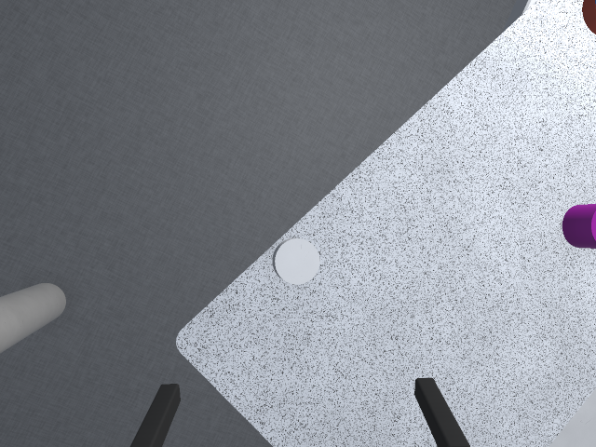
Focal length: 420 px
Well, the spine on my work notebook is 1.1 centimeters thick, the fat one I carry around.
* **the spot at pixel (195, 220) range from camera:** 104.8 centimeters
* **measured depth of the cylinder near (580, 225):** 41.9 centimeters
